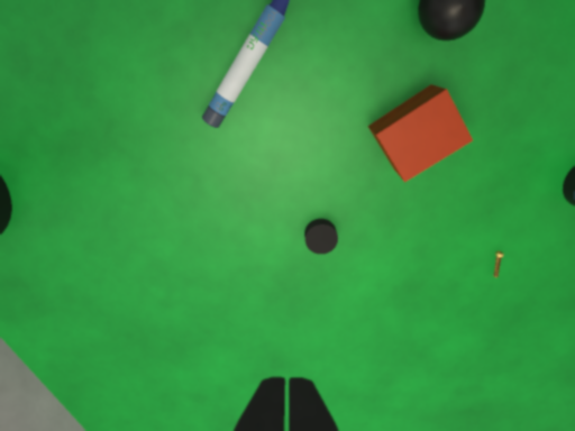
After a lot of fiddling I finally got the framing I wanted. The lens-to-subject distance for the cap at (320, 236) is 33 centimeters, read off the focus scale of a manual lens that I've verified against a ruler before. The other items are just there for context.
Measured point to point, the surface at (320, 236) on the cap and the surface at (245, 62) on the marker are 14 centimeters apart.
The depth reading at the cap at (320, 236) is 33 centimeters.
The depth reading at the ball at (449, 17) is 25 centimeters.
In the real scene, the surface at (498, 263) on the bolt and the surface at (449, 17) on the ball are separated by 20 centimeters, point to point.
